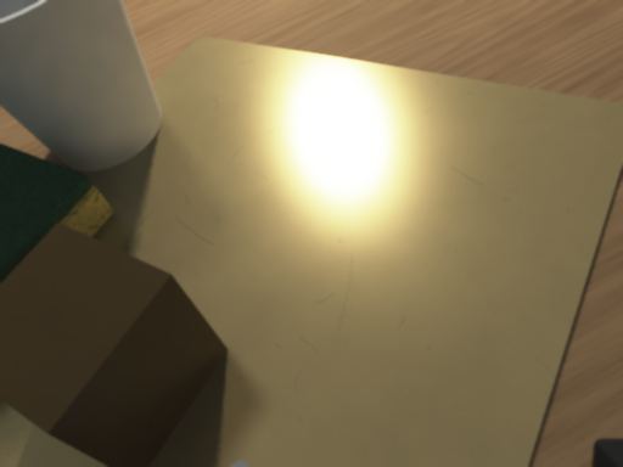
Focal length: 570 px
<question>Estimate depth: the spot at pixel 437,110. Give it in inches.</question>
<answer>10 inches</answer>
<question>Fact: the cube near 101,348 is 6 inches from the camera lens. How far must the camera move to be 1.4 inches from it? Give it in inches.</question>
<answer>4.6 inches</answer>
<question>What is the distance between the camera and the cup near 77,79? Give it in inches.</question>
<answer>9.1 inches</answer>
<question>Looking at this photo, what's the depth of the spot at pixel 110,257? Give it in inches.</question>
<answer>6.7 inches</answer>
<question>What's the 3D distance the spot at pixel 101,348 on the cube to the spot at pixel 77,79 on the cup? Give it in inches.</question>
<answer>5.1 inches</answer>
